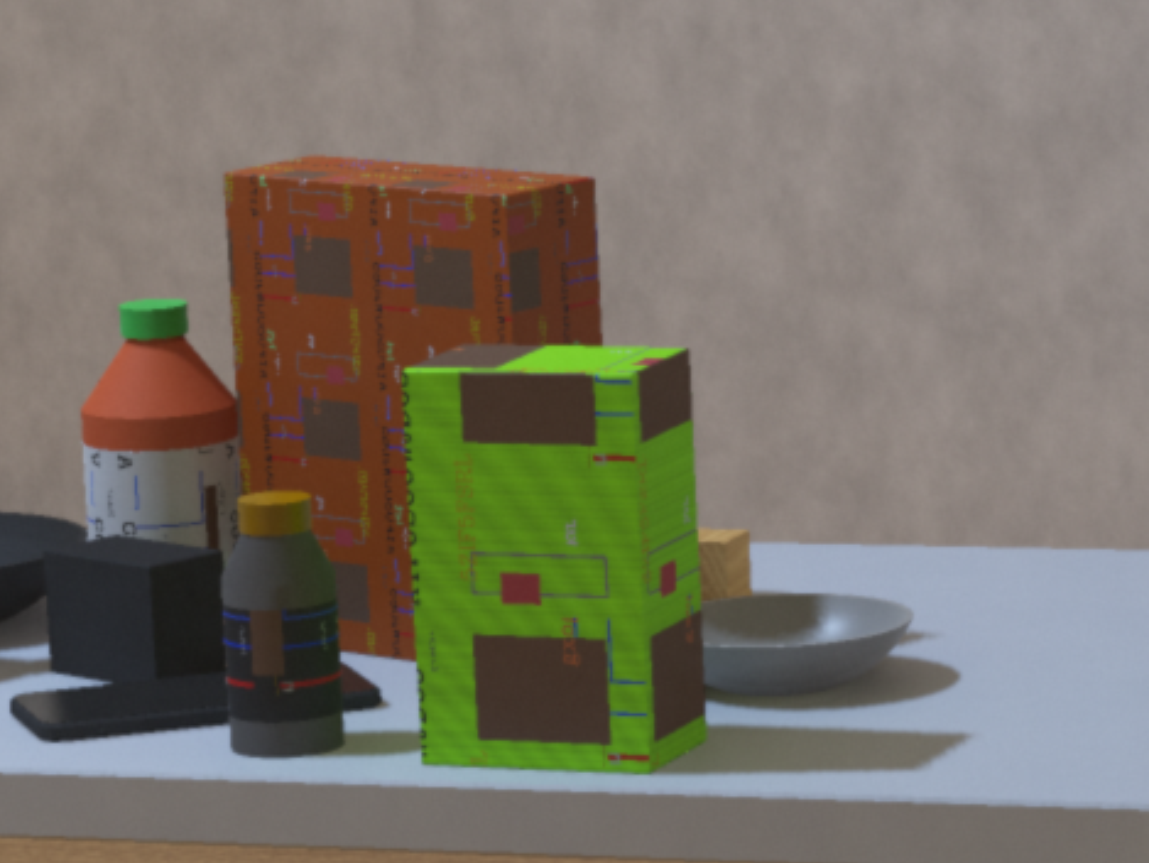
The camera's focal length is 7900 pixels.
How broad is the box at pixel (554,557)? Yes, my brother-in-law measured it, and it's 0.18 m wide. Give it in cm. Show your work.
Physical size = 18.0 cm, as given
So the width is 18.0 cm.
